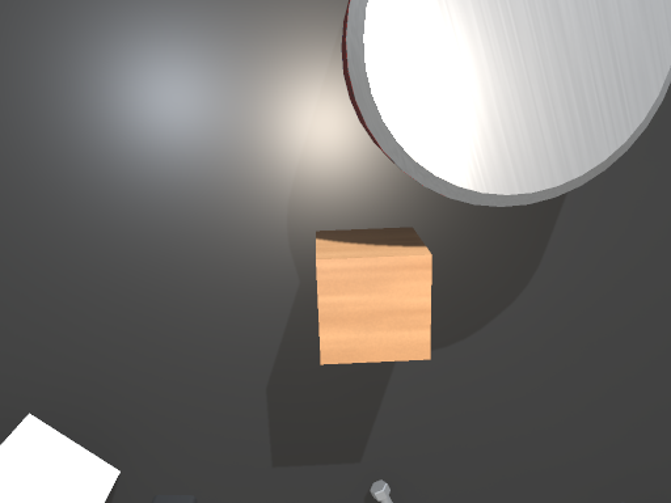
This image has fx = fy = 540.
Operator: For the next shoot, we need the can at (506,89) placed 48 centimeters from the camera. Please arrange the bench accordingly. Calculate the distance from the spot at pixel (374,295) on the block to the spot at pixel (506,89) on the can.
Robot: My estimate is 6.4 centimeters.
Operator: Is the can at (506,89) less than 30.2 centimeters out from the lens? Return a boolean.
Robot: True
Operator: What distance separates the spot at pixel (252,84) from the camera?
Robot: Roughly 16.6 centimeters from the viewpoint.
